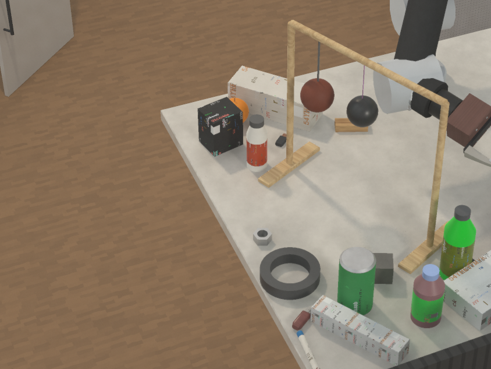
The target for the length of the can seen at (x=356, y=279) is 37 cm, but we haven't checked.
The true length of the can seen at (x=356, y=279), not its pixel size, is 12 cm.
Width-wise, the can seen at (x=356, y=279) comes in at 7 cm.
